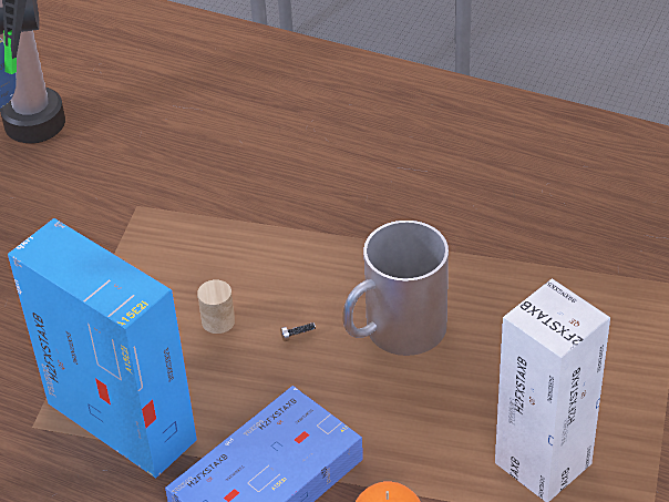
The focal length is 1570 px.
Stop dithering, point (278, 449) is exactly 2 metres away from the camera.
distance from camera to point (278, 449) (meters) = 2
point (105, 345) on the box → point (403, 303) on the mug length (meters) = 0.42
